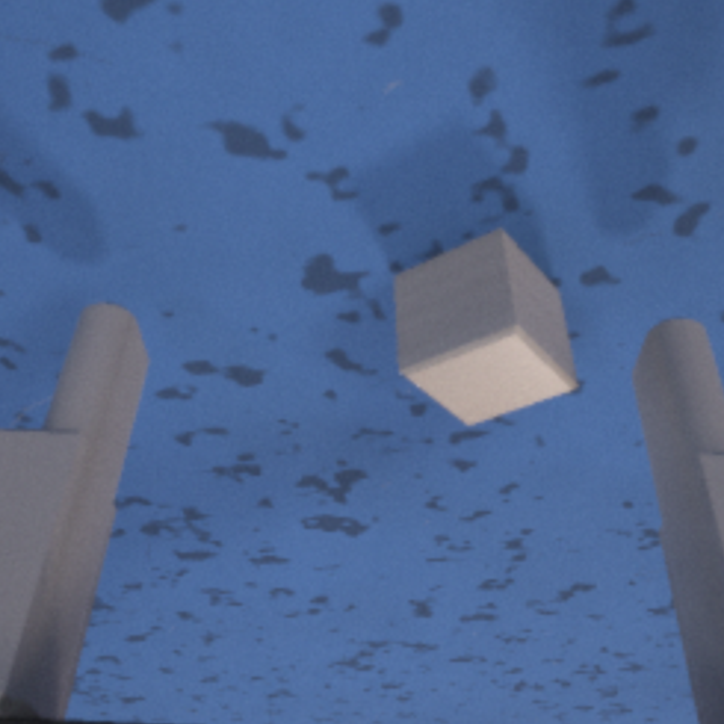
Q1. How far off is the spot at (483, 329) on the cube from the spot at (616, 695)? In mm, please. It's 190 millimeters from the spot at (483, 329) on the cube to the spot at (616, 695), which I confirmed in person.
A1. 190 millimeters

